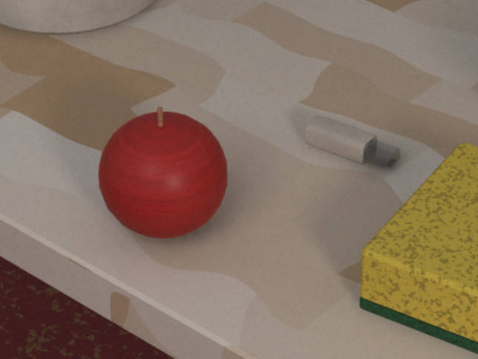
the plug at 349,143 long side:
0.053m
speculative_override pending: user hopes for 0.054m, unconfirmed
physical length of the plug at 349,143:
0.053m
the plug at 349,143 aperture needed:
0.017m
